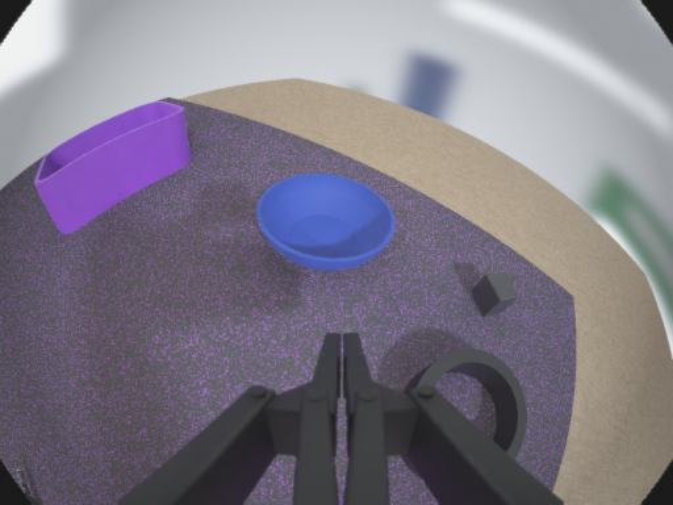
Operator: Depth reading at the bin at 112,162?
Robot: 19.1 cm.
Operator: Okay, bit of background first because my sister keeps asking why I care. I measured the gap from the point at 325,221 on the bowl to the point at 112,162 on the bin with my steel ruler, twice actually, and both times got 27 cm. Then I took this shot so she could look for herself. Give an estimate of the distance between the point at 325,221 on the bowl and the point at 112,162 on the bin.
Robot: 27 cm.
